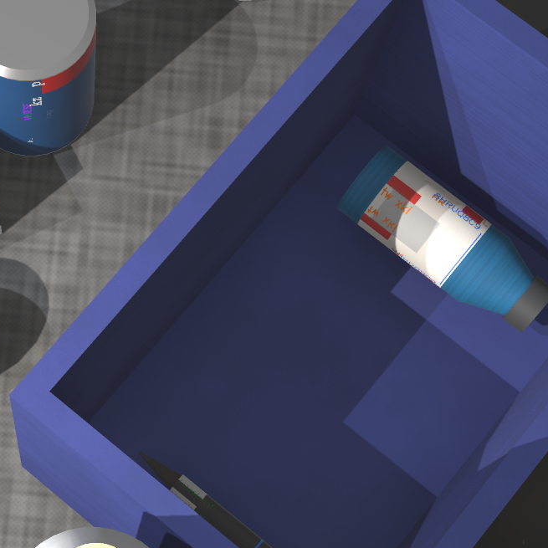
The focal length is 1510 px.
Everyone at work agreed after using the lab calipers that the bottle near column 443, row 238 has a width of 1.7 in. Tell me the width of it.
1.7 in
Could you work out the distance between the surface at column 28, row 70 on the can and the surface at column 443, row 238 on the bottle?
approximately 9.5 in
